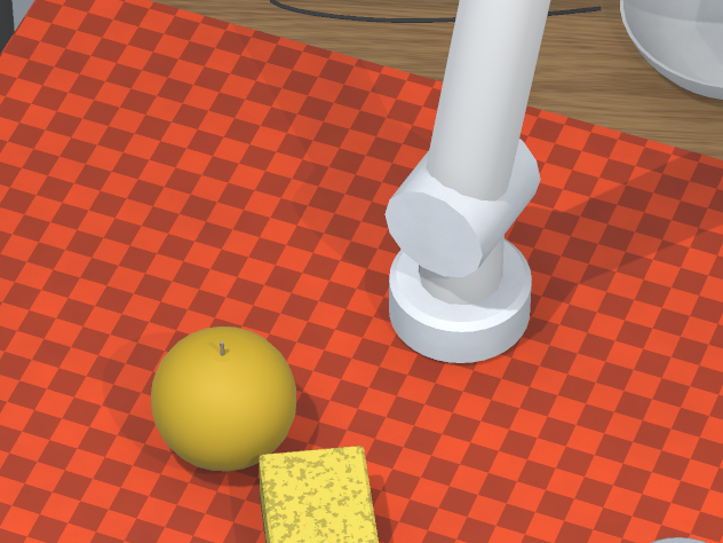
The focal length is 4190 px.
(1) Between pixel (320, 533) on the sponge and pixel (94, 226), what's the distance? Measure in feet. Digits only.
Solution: 1
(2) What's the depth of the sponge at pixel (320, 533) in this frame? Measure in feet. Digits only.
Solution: 7.5
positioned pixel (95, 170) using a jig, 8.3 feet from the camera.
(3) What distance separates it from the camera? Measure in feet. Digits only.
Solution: 8.3
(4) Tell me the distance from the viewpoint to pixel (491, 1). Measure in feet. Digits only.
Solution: 7.3
